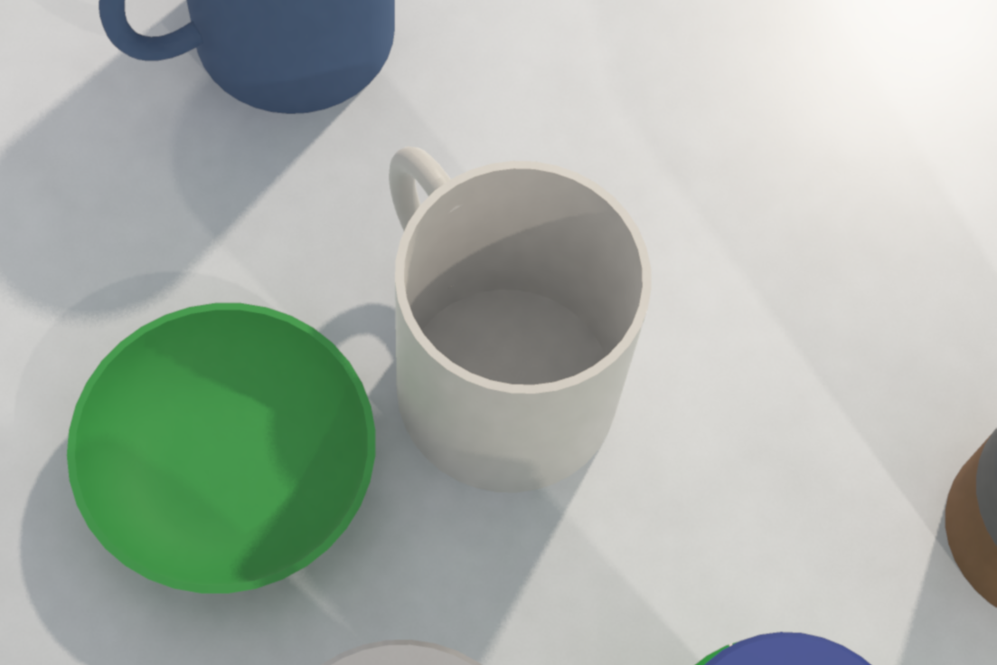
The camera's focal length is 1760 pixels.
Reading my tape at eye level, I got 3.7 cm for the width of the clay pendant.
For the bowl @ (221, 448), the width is 11.3 cm.
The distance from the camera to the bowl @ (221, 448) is 67.2 cm.
